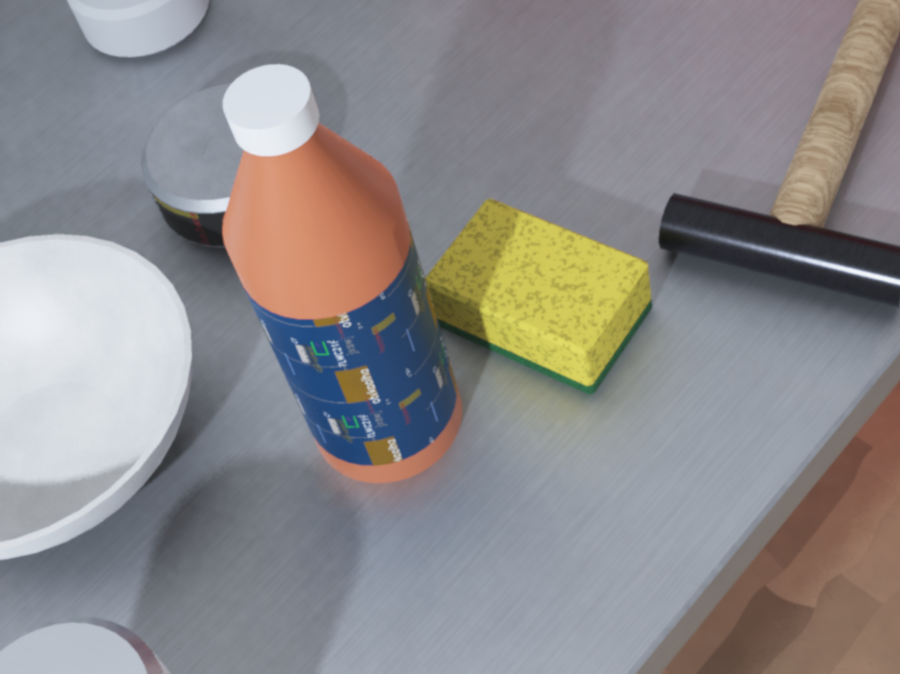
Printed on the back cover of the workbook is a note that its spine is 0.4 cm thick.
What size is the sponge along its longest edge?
9.1 cm, roughly.
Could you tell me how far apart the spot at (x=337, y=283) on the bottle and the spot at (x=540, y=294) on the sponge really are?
About 13.9 cm.
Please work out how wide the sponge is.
My estimate is 6.3 cm.
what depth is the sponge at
Its depth is about 65.3 cm.
